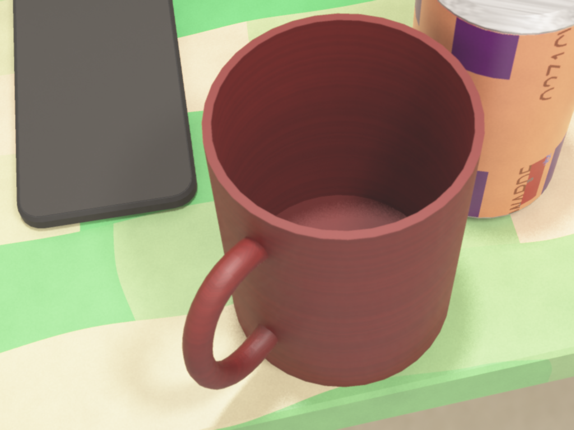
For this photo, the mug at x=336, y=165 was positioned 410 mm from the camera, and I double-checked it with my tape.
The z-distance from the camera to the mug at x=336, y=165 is 410 mm.
